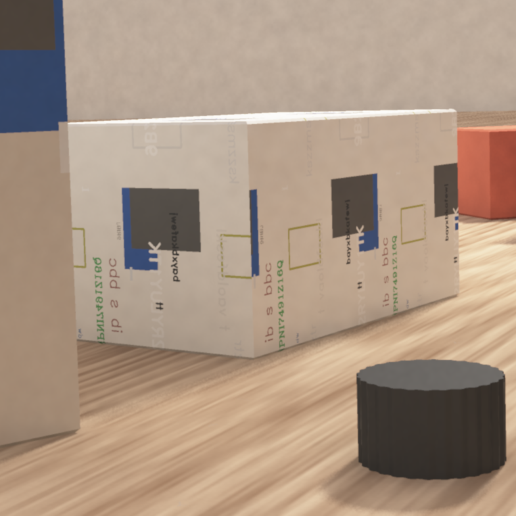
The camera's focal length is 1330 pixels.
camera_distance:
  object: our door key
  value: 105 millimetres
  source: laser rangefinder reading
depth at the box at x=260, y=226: 353 millimetres
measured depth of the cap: 239 millimetres
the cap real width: 27 millimetres
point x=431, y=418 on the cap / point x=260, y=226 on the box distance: 123 millimetres
